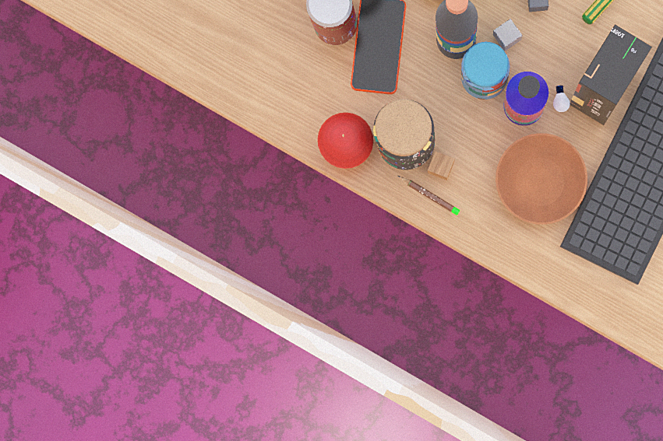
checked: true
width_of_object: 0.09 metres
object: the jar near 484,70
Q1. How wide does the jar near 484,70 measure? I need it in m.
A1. 0.09 meters

